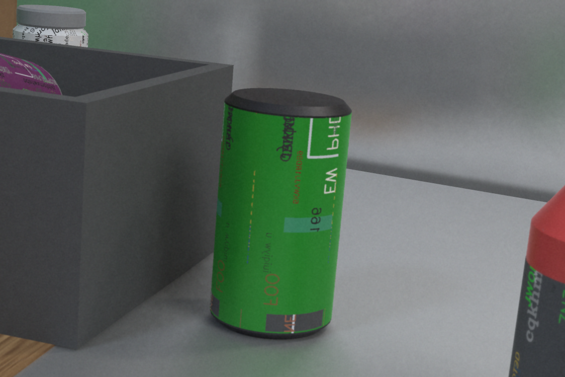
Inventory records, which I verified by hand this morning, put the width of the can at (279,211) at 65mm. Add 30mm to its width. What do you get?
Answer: It works out to 95mm.
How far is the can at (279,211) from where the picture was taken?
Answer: The depth is 526mm.
